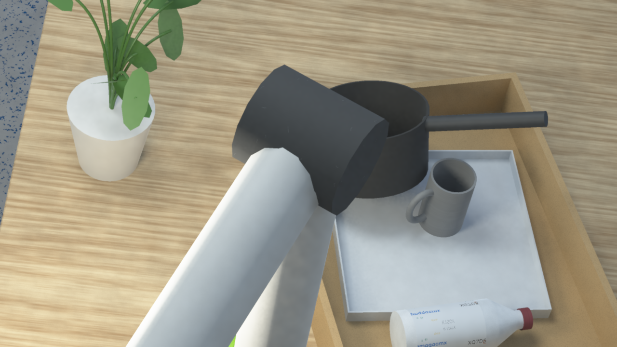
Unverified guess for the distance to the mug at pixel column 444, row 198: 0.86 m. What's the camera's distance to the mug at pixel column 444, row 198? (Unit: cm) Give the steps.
Physical size ~ 11.4 cm
Opposite edges: (426, 231), (465, 162)
Size in pixels = sqrt((465 - 426)**2 + (231 - 162)**2) = 79 px
Focal length ~ 1610 px
Depth = focal length * physical size / size in pixels = 1610 * 11.4 / 79 = 232.3 cm
